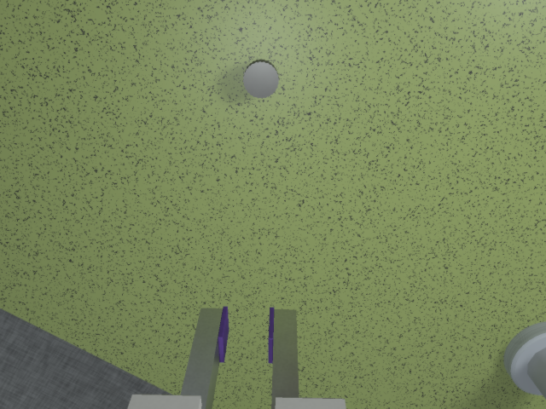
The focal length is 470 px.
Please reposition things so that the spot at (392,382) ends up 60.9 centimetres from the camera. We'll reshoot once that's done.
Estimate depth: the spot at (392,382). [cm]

Approx. 55.3 centimetres.

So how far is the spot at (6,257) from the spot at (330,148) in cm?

Approx. 35 centimetres.

